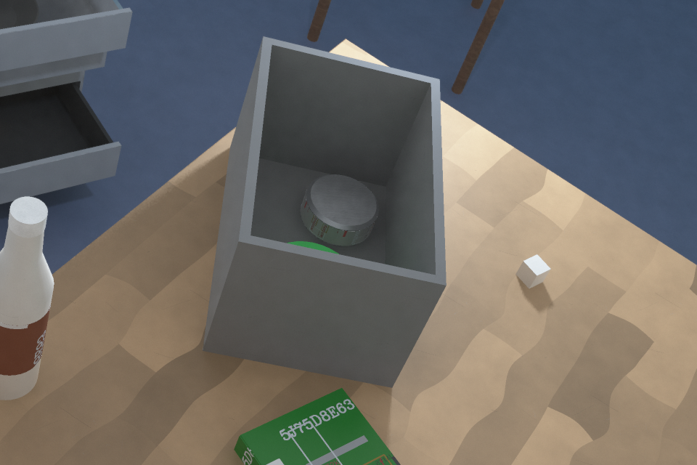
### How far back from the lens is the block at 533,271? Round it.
Maybe 144 cm.

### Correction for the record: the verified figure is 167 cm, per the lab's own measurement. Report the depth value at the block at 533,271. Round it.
You said it's 167 cm.

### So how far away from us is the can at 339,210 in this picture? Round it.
162 cm.

